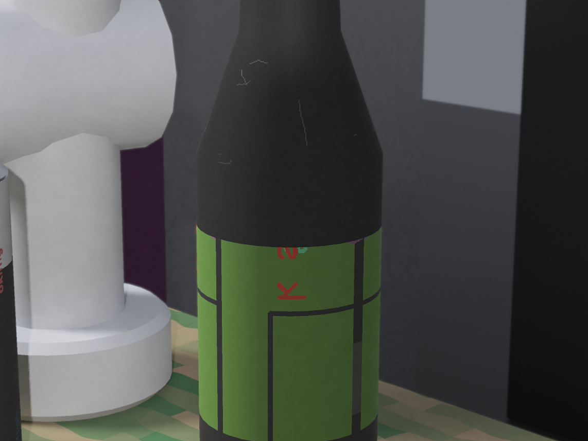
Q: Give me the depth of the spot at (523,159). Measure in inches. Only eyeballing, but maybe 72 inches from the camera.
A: The camera is 98.3 inches from the spot at (523,159).
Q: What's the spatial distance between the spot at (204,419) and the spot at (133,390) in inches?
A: Estimated: 5.5 inches.
